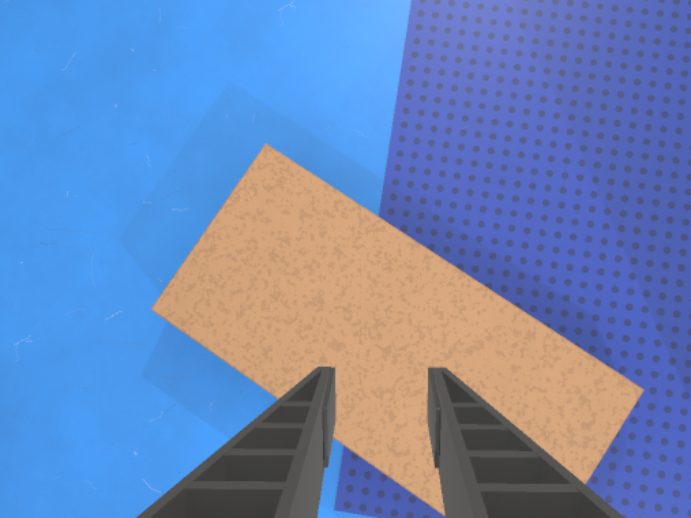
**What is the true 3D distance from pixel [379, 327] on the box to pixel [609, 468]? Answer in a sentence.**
Taking depth into account, pixel [379, 327] on the box and pixel [609, 468] are 146 mm apart.

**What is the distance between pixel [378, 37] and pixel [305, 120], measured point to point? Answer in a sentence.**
The distance from pixel [378, 37] to pixel [305, 120] is 66 mm.

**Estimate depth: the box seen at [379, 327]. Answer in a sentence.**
The distance from the camera to the box seen at [379, 327] is 284 mm.

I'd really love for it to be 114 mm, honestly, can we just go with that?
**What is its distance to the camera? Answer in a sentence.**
The box seen at [379, 327] has a depth from the camera of 284 mm.

